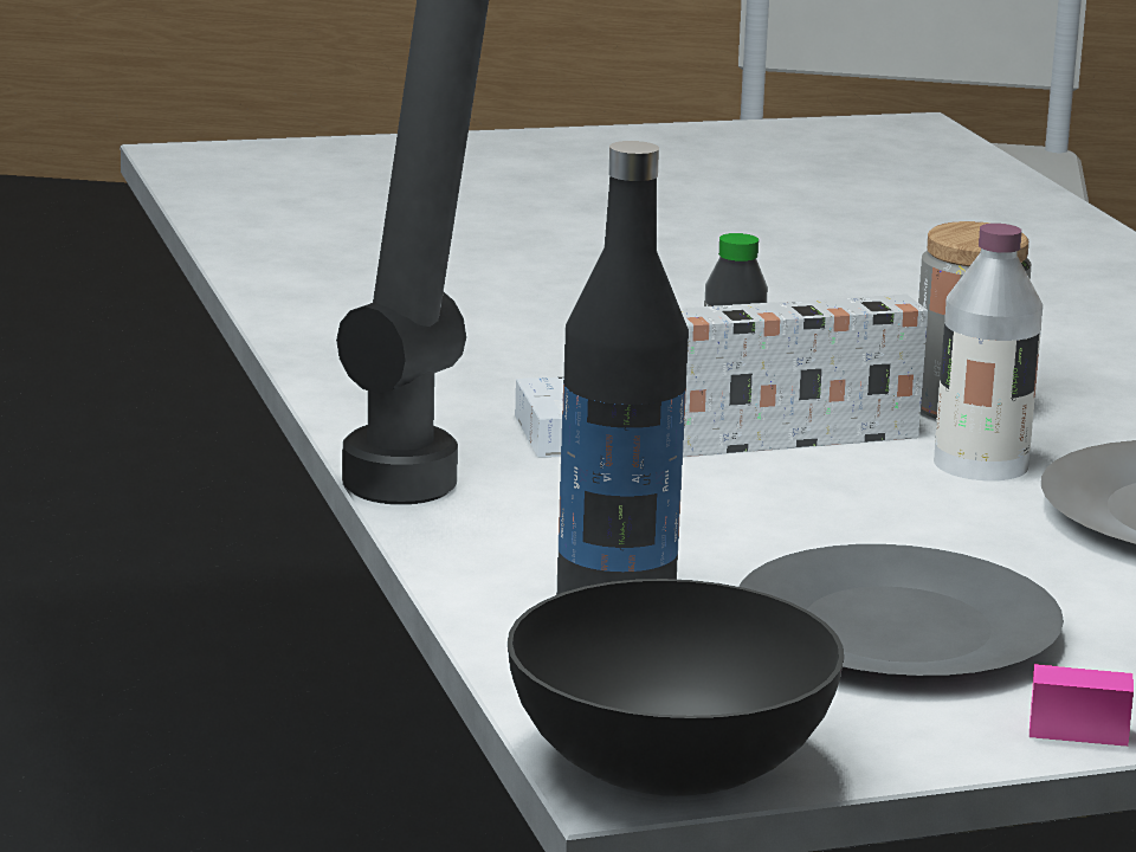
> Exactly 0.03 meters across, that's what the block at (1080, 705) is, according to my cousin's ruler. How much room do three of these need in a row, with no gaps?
0.09 meters
